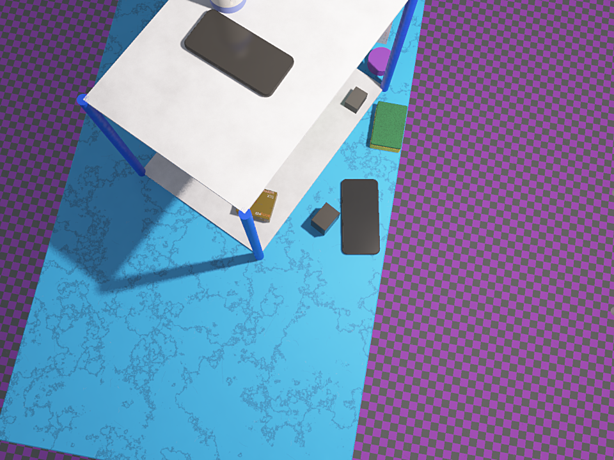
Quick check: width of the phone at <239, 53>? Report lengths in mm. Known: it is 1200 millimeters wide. Roughly 71 millimeters. The 1200 millimeters figure must have the wrong number or unit.
